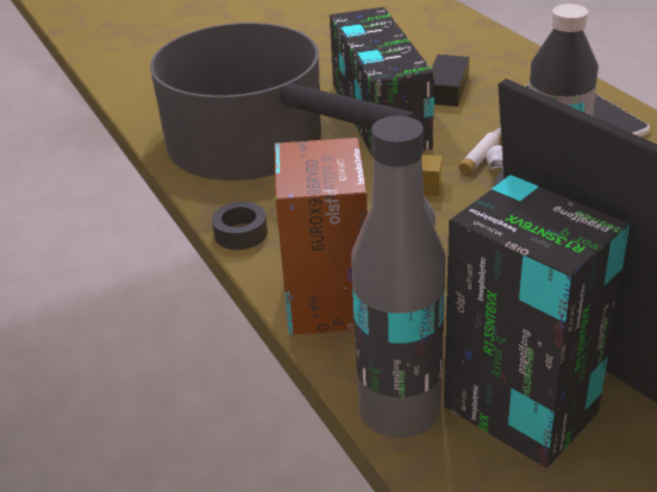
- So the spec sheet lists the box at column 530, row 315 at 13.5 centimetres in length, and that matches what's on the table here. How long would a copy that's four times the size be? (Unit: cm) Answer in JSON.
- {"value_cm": 54}
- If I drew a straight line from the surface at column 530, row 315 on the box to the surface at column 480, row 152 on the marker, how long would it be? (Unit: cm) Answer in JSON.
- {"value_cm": 29.2}
